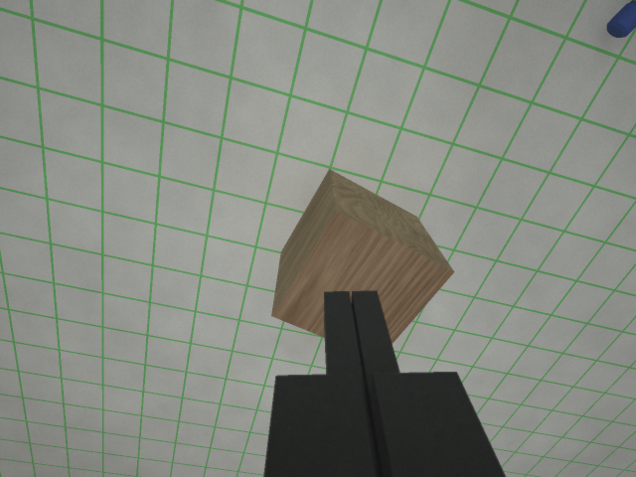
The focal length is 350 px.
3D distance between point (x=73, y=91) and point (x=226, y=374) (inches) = 6.7
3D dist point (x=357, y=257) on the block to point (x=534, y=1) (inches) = 4.6
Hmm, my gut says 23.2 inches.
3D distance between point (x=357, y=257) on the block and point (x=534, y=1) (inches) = 4.6
